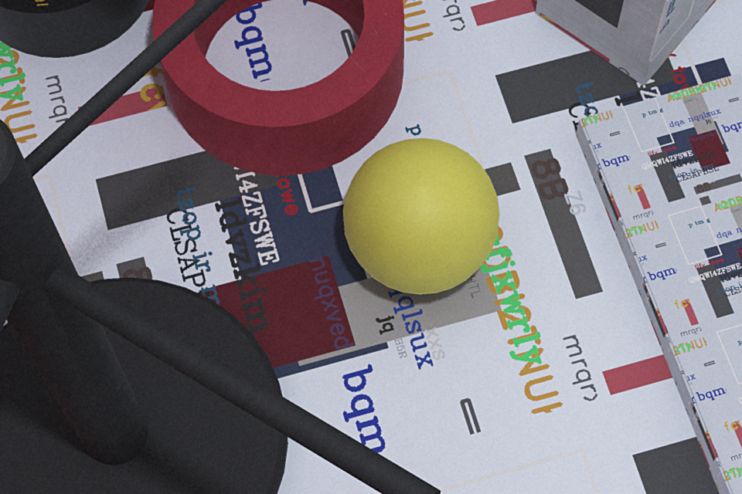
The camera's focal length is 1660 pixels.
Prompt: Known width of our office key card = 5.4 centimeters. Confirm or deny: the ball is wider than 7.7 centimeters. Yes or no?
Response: No

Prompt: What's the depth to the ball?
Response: Roughly 67.4 centimeters

